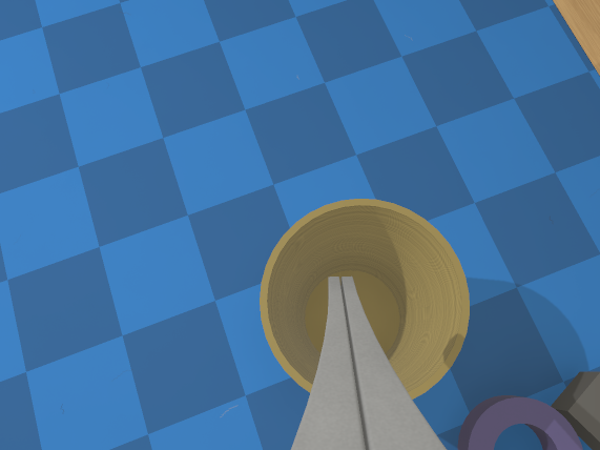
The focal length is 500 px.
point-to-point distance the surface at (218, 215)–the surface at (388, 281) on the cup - 4.2 in
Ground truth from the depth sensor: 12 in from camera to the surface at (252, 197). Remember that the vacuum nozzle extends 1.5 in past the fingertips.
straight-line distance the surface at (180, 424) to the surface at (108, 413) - 1.5 in
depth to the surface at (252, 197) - 12 in
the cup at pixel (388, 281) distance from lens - 10.9 in
